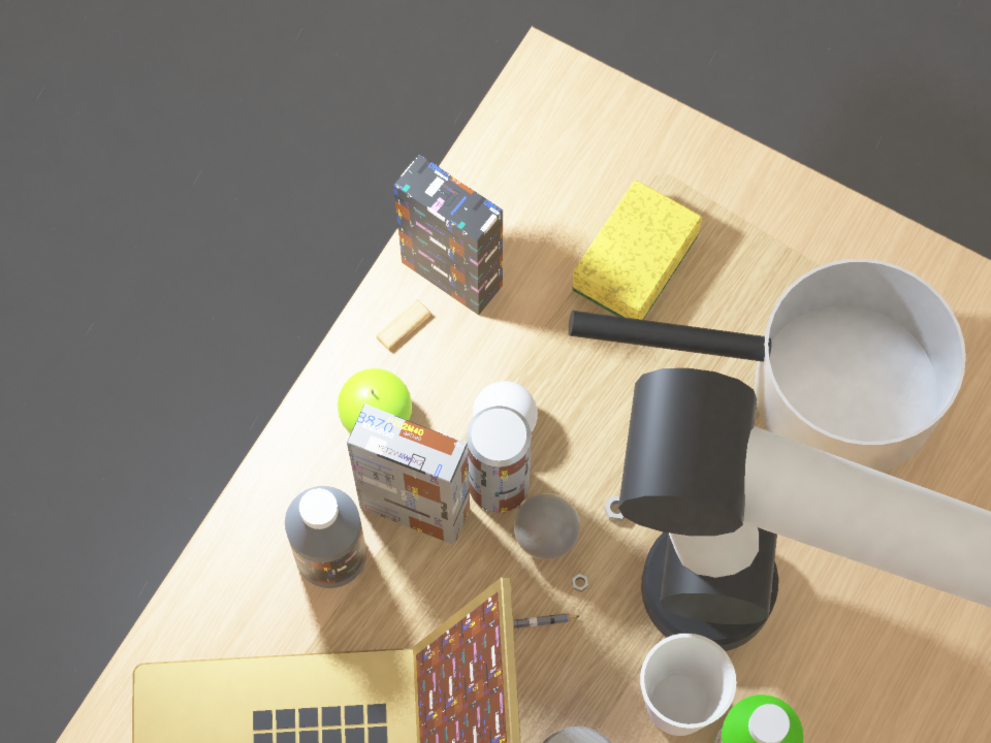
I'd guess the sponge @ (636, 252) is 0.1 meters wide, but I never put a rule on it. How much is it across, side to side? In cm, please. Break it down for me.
Depth ≈ 183.8 cm
Edge pixels: (601, 230), (671, 275)
Apparent span = √((671 - 601)² + (275 - 230)²) = 83 px
Focal length ≈ 2060 px
True span = depth × apparent span / focal length = 183.8 × 83 / 2060 = 7.4 cm
